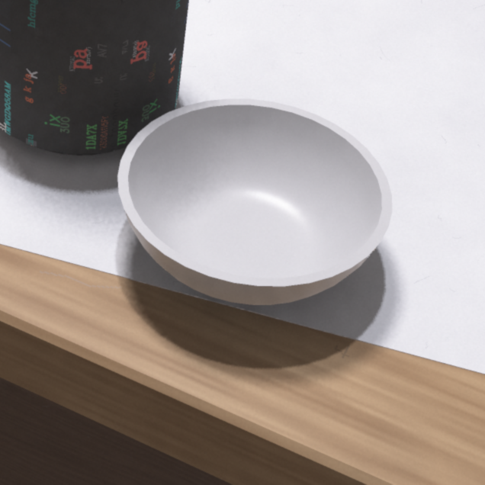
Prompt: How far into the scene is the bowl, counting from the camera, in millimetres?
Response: 425 mm.

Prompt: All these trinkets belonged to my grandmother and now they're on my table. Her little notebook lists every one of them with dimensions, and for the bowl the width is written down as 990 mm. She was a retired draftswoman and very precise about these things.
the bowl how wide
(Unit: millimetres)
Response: 990 mm can't be right. It looks like about 78 mm.

